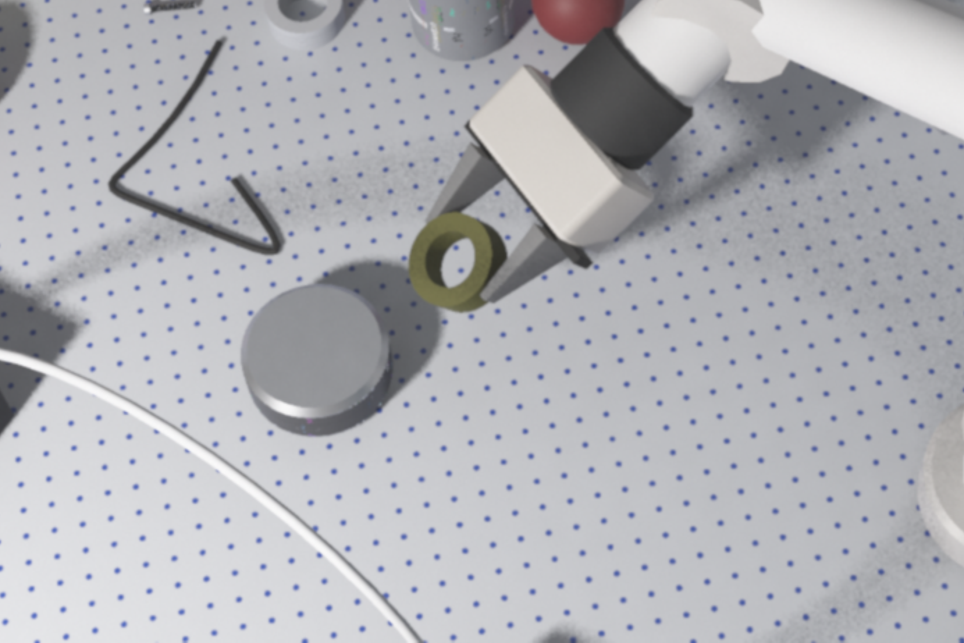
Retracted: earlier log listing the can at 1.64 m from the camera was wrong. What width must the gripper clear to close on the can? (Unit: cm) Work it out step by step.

Distance ~ 124.1 cm
Edge pixels: (246, 378), (389, 342)
Size in pixels = sqrt((389 - 246)**2 + (378 - 342)**2) = 147 px
Focal length ~ 2180 px
True size = distance * size in pixels / focal length = 124.1 * 147 / 2180 = 8.4 cm
